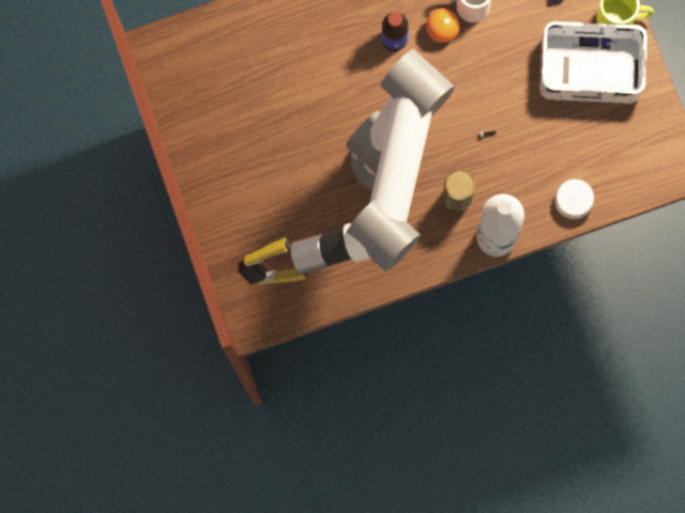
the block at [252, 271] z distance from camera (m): 4.22
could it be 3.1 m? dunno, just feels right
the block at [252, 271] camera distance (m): 4.22
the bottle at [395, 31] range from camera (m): 4.42
